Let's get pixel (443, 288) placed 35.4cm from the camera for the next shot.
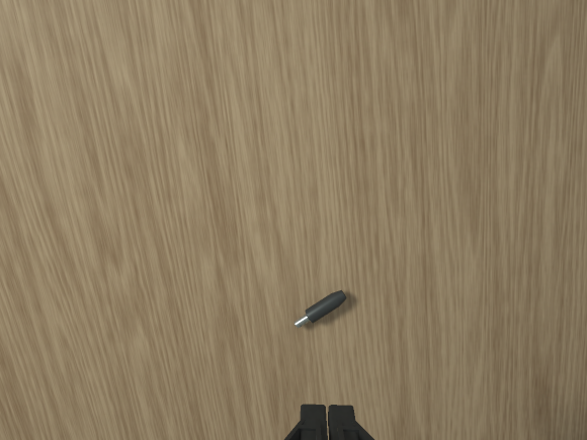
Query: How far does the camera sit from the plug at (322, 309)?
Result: 27.8cm
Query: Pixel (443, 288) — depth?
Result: 29cm
